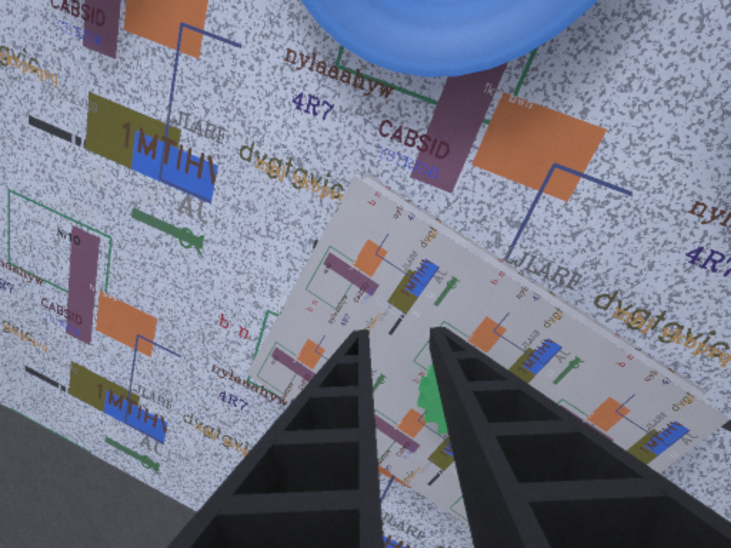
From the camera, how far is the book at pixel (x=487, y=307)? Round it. Approximately 8 in
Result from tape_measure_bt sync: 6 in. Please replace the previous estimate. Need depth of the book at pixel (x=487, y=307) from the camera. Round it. 6 in
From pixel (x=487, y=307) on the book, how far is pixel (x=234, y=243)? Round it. Approximately 5 in
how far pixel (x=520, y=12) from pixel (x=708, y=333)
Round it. Approximately 5 in
